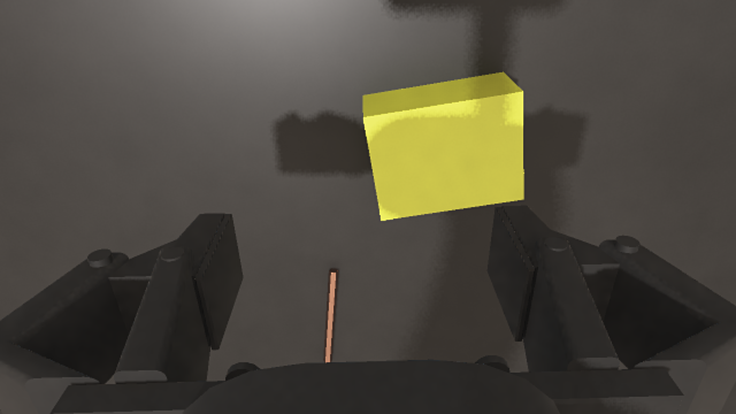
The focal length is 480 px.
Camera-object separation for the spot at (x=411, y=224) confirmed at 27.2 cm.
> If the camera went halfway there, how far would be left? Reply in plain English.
Going by the figure you gave, it's 13.6 cm.
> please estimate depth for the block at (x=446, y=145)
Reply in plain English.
Depth: 21.3 cm.
